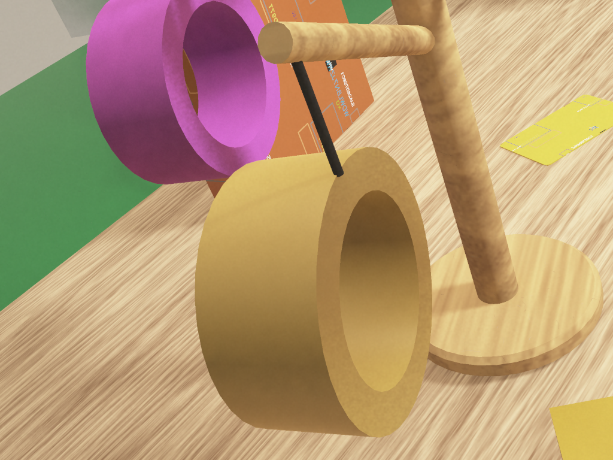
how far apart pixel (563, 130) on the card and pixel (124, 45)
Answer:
About 13.4 inches.
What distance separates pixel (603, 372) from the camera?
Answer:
About 14.5 inches.
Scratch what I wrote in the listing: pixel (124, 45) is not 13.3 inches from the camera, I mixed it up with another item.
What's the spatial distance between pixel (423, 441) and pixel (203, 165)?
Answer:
About 6.9 inches.
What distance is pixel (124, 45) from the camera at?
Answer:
About 14.3 inches.
